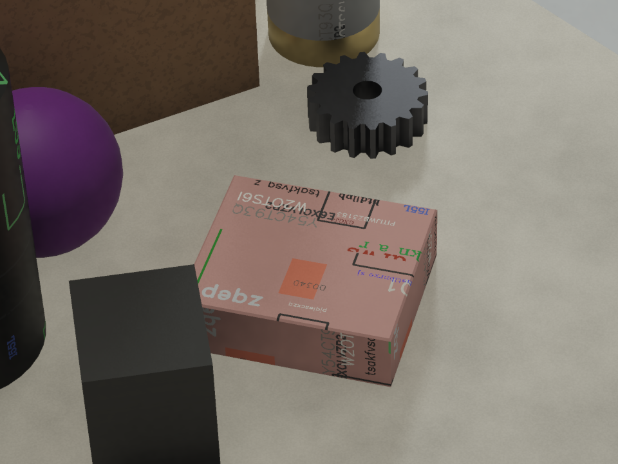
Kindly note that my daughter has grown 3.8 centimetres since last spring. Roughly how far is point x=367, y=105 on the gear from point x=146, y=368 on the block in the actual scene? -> 20.6 centimetres.
